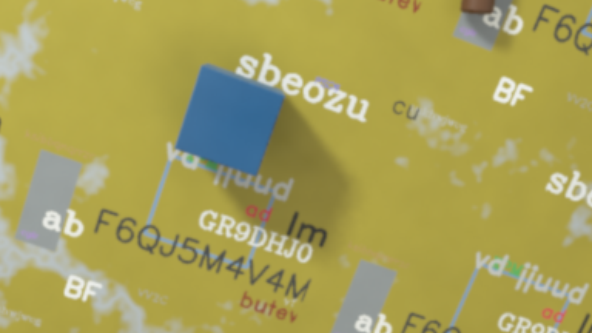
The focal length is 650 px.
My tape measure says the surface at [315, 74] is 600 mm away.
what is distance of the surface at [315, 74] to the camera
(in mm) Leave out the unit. 600
